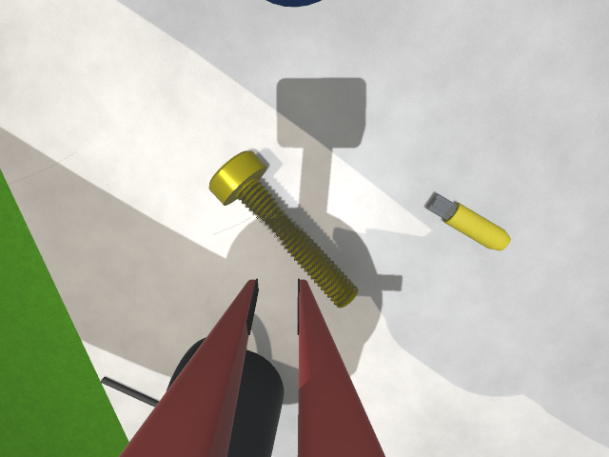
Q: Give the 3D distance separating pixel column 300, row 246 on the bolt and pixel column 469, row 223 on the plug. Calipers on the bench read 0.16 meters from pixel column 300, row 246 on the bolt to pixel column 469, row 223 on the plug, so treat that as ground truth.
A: 0.16 meters.
